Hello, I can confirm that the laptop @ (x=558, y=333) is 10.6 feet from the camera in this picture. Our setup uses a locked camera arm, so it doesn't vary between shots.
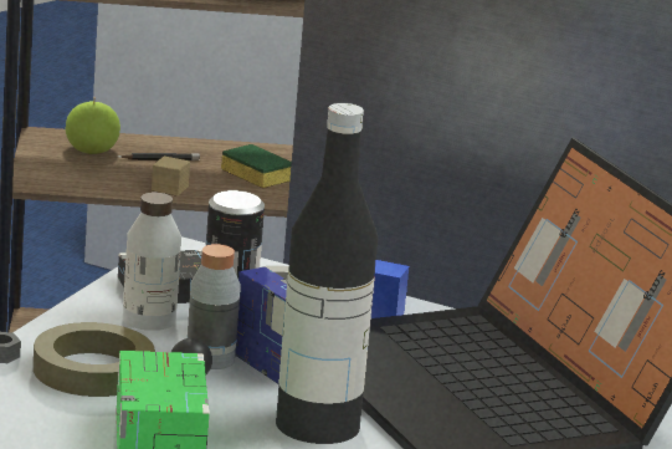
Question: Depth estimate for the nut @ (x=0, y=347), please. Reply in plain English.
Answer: The camera depth at the nut @ (x=0, y=347) is 10.3 feet.

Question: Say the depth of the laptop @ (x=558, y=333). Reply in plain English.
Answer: Seen from the camera, the laptop @ (x=558, y=333) lies at a depth of 10.6 feet.

